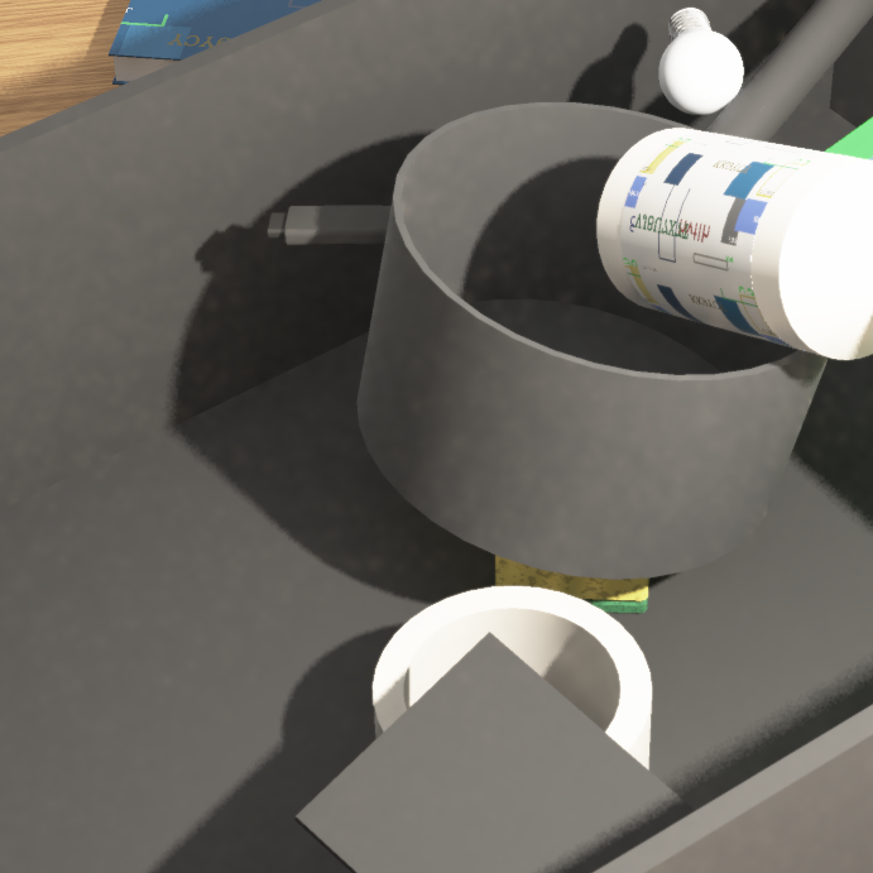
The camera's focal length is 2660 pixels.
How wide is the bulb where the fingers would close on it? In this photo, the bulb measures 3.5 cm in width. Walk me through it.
Real size ≈ 3.5 cm (given)
No estimate is needed, so the answer is 3.5 cm.
